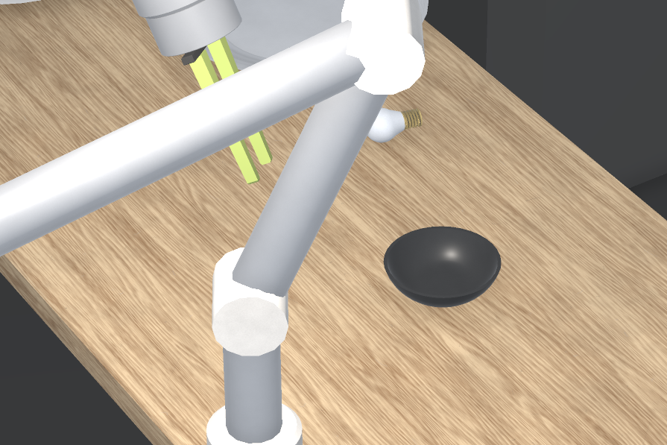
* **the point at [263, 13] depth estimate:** 9.3 ft
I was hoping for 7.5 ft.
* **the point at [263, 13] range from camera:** 9.3 ft
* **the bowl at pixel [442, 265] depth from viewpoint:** 8.3 ft
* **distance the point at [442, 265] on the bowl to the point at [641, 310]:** 0.6 ft
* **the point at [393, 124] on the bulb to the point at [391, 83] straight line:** 1.9 ft
